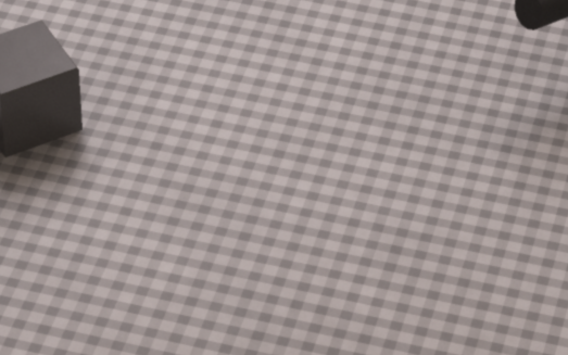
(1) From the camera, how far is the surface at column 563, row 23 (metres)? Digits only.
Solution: 1.47
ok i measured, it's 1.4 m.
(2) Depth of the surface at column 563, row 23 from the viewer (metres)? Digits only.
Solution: 1.4
